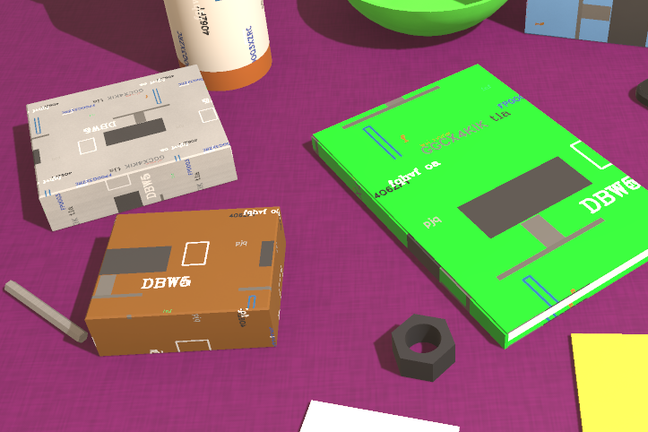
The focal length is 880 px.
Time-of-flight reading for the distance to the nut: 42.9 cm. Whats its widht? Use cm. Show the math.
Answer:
Distance from the camera ≈ 42.9 cm (as stated)
Opposite edges: (393, 347), (454, 347)
Apparent span = 454 - 393 = 61 px
True span = distance from the camera · apparent span / focal length = 42.9 · 61 / 880 = 3.0 cm
